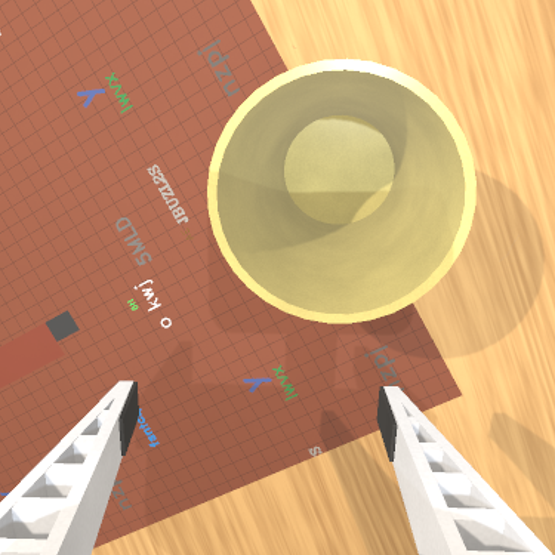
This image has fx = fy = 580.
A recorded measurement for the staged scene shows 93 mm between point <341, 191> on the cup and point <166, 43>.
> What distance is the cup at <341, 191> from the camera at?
approx. 234 mm
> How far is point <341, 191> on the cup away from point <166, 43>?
93 mm
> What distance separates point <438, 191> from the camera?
approx. 172 mm
